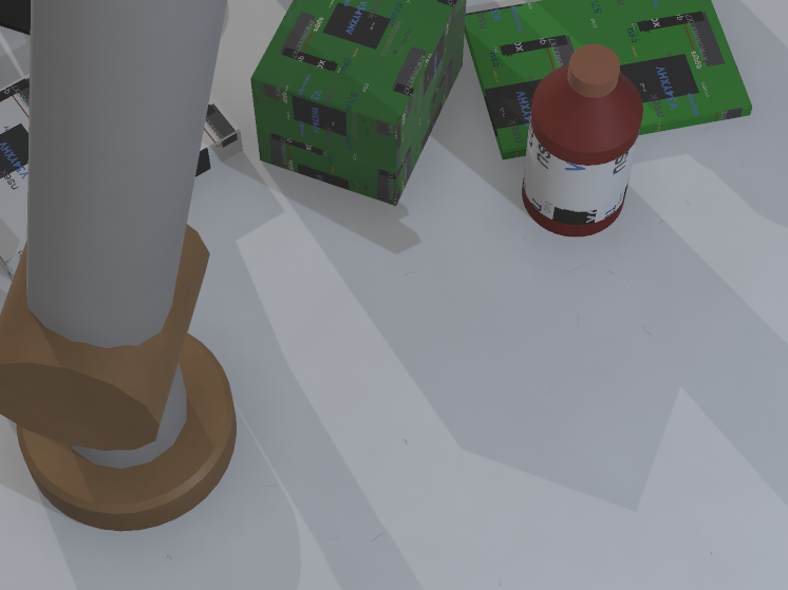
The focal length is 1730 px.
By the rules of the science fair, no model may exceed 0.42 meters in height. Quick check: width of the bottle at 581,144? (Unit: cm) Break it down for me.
Distance from the camera: about 106.6 cm
Edge pixels: (528, 133), (635, 147)
Size in the image = sqrt((635 - 528)^2 + (147 - 133)^2) = 108 px
Actual size = distance from the camera * size in the image / focal length = 106.6 * 108 / 1730 = 6.7 cm
